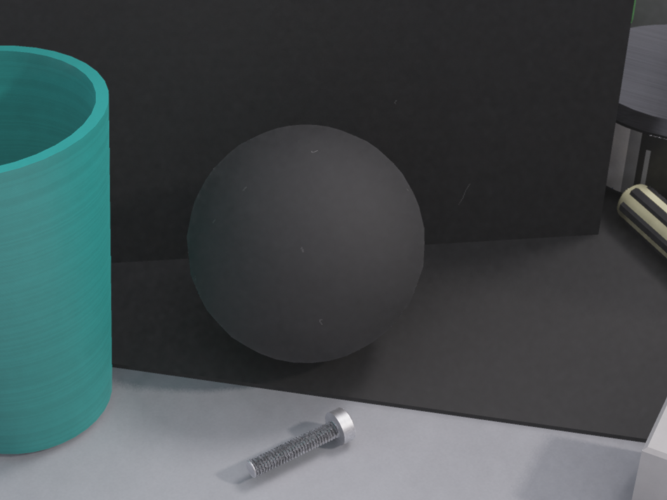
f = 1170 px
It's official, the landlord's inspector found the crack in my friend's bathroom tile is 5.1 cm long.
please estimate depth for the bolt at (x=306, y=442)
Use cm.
30.8 cm
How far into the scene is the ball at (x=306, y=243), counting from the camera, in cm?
29.8 cm
